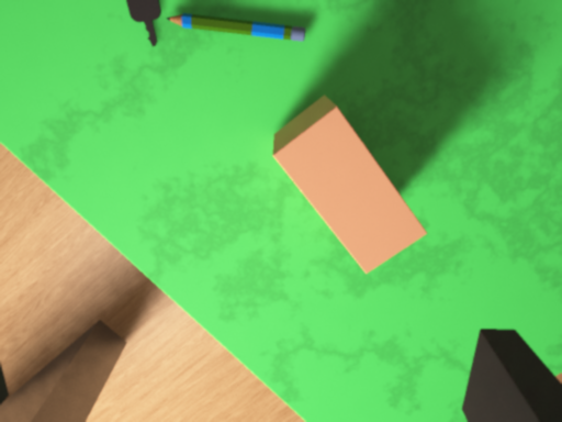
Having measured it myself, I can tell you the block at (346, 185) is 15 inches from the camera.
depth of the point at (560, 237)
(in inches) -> 20.2 inches.
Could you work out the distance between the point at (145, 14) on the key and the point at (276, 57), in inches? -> 5.2 inches.
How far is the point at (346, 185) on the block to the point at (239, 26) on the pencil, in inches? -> 7.4 inches.
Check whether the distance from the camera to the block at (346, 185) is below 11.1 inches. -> No.
